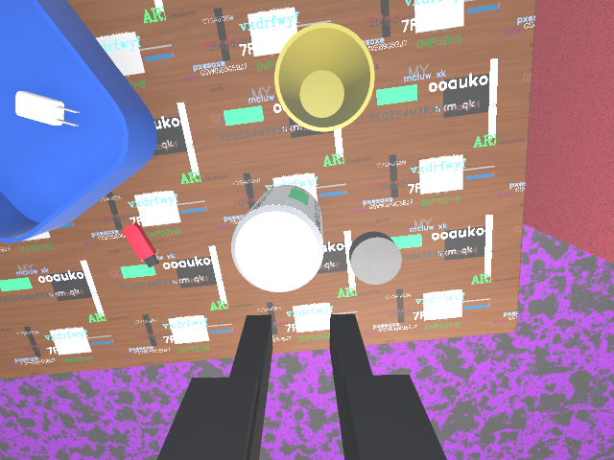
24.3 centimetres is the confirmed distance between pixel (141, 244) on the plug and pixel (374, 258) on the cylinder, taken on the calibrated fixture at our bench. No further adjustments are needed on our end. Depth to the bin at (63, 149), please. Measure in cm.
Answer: 32.5
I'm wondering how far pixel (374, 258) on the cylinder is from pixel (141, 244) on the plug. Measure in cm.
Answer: 24.3
